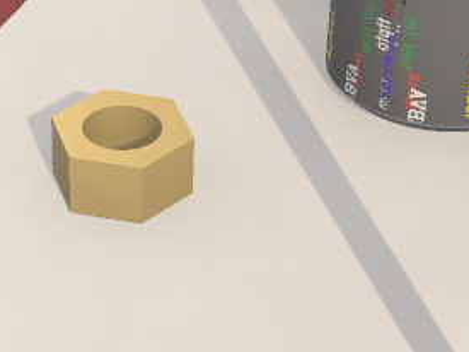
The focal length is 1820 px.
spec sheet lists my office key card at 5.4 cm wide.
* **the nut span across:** 4.2 cm
